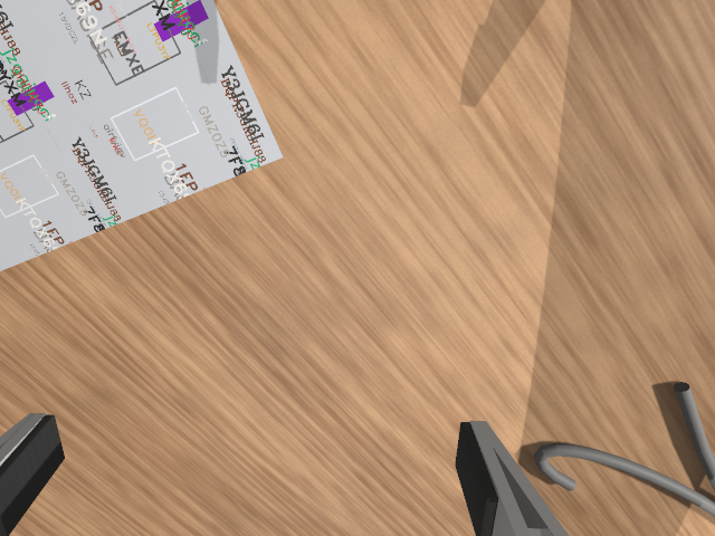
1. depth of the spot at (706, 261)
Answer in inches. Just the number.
7.2
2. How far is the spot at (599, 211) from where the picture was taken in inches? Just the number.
7
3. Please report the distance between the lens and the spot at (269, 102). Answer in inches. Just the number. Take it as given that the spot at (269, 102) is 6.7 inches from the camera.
6.7
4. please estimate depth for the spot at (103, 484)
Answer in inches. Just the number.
10.4
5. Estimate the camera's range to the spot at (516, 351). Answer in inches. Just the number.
8.2
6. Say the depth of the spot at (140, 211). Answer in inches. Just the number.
7.5
